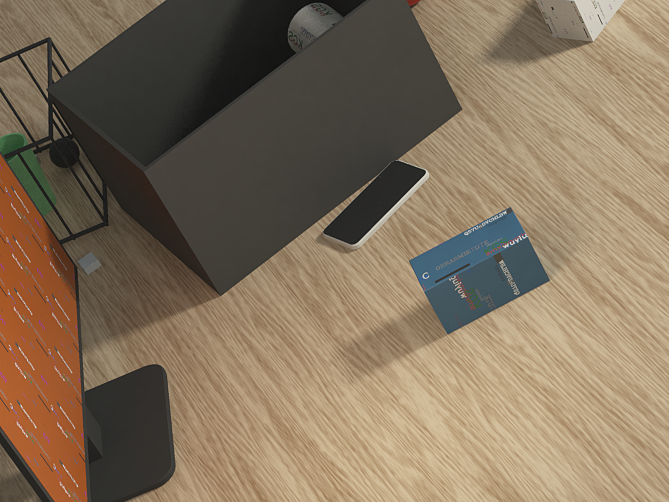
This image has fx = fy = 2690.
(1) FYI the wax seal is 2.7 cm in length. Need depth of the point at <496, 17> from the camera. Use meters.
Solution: 3.61
